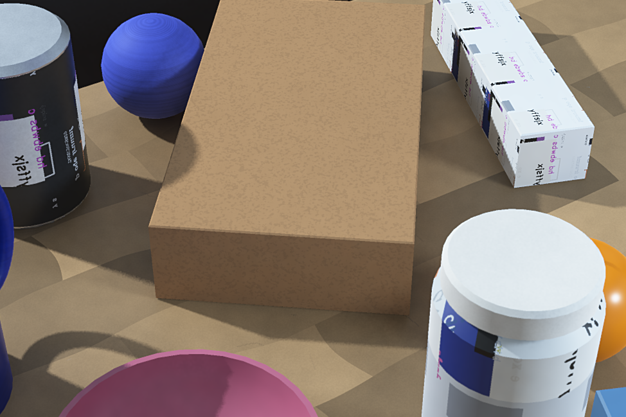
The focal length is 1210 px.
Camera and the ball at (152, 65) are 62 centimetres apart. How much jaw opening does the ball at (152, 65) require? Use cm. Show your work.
Depth ≈ 62.0 cm (as stated)
Edge pixels: (103, 50), (194, 79)
Size in pixels = √((194 - 103)² + (79 - 50)²) = 96 px
Actual size = depth × size in pixels / focal length = 62.0 × 96 / 1210 = 4.9 cm
